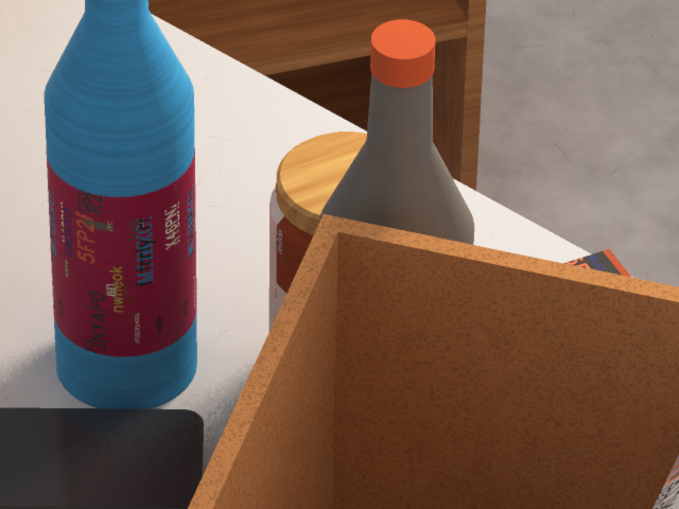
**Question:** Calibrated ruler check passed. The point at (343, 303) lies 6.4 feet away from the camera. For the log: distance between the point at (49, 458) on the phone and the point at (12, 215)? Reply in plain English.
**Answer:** From the point at (49, 458) on the phone to the point at (12, 215) it is 0.7 feet.

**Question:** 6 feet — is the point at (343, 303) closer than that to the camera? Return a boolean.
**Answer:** False

